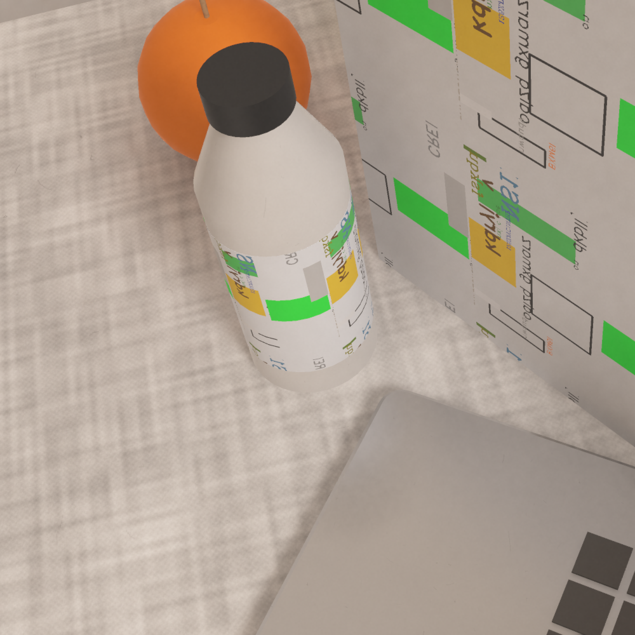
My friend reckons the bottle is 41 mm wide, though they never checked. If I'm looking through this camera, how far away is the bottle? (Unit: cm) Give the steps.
True size: about 5.2 cm
Opposite edges: (210, 240), (351, 193)
Apparent size = sqrt((351 - 210)^2 + (240 - 193)^2) = 149 px
Focal length: about 1180 px
Distance from the camera = focal length * true size / apparent size = 1180 * 5.2 / 149 = 41.2 cm
